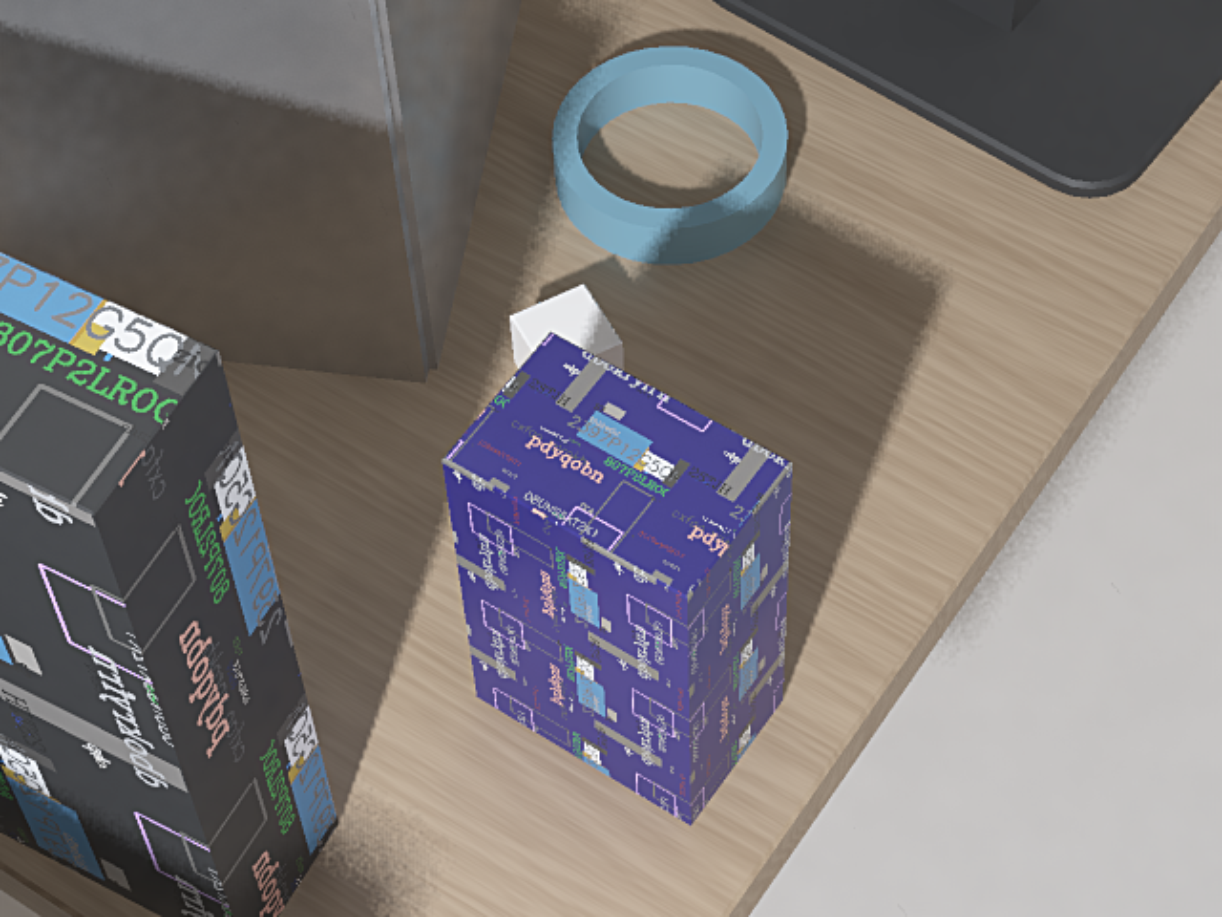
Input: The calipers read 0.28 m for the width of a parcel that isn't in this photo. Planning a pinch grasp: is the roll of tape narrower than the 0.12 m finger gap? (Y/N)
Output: Y
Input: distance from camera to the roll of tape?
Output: 1.18 m
